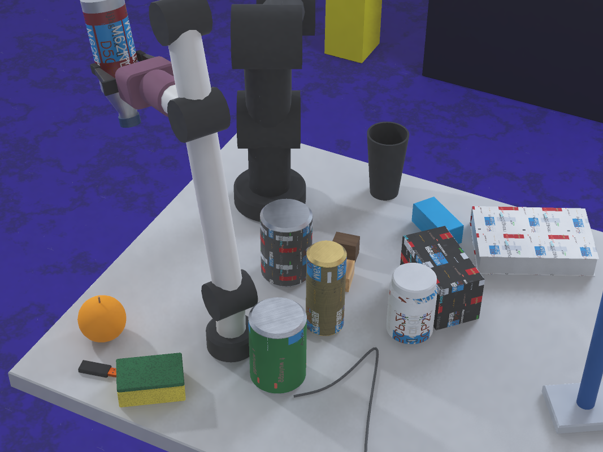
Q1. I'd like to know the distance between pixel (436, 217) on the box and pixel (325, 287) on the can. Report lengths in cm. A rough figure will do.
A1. 28

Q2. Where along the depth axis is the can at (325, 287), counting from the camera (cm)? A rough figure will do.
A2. 148

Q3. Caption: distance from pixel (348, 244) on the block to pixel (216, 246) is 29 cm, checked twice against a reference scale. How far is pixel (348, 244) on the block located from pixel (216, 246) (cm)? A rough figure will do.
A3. 29

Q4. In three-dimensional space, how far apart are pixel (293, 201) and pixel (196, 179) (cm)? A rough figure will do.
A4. 25

